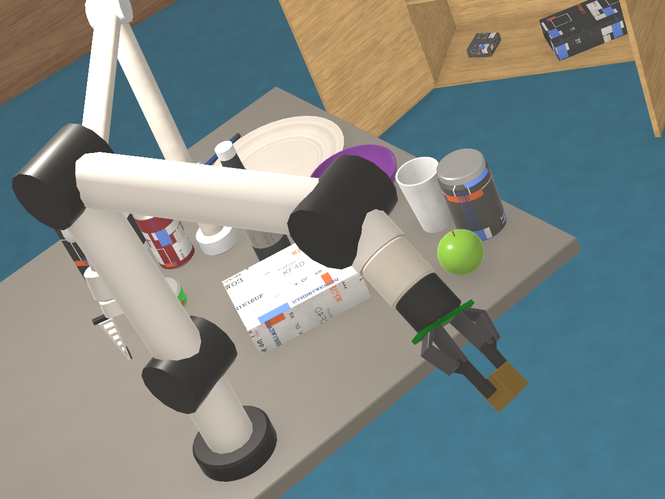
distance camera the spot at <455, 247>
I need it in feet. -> about 7.1 ft
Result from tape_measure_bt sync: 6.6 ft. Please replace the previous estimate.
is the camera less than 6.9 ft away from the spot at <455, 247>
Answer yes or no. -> yes
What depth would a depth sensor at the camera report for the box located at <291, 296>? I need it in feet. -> about 6.8 ft
